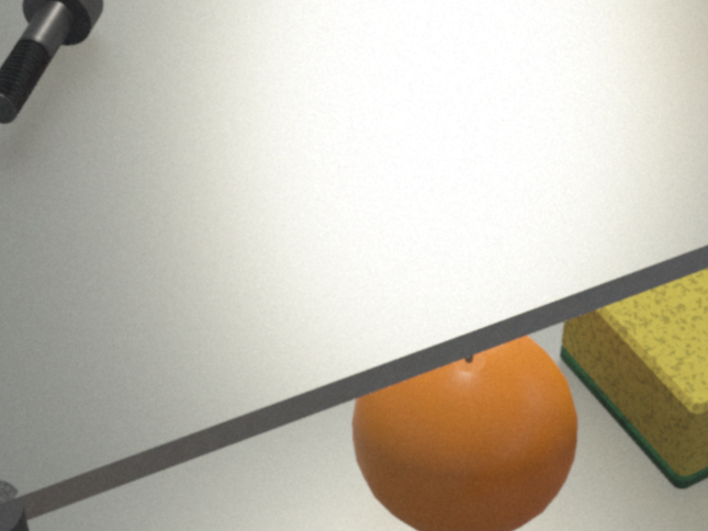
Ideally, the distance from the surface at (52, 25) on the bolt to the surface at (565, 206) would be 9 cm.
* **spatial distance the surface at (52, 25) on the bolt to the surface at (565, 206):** 11 cm
